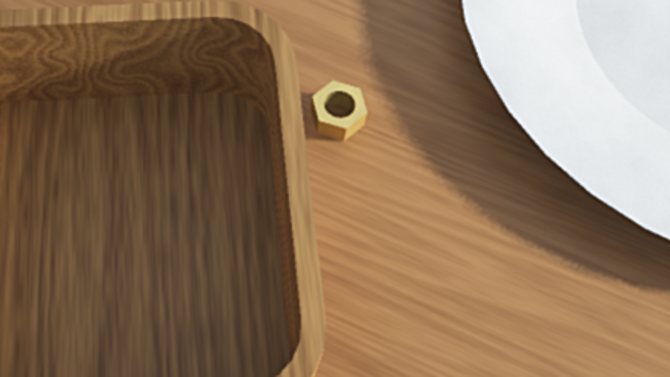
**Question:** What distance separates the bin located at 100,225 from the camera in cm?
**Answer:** 33.9 centimeters

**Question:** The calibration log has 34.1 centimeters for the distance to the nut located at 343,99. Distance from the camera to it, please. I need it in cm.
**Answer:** 34.1 centimeters

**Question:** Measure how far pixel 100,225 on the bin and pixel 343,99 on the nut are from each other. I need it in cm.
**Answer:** 10.2 centimeters

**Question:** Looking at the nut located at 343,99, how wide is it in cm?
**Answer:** 2 centimeters

